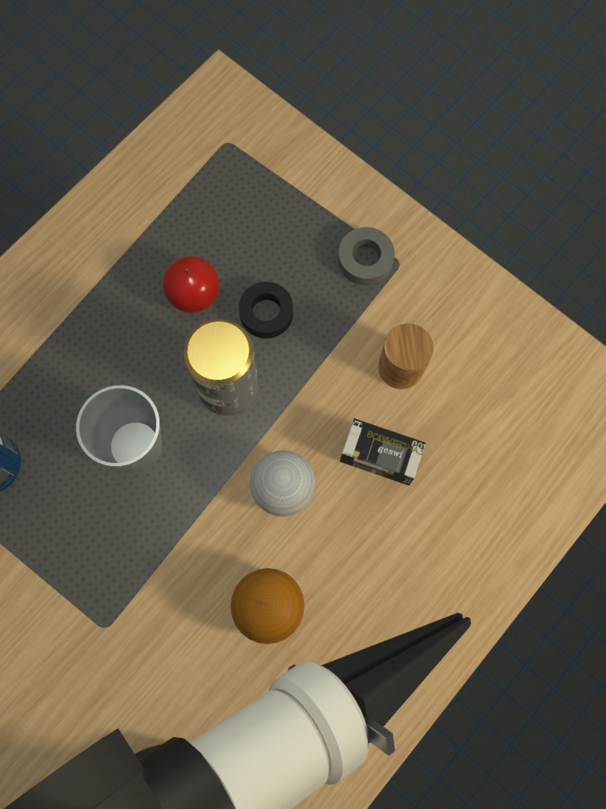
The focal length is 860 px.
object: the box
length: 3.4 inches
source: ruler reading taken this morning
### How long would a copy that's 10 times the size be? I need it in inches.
34 inches

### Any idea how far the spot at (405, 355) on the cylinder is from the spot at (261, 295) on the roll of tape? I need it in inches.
8 inches

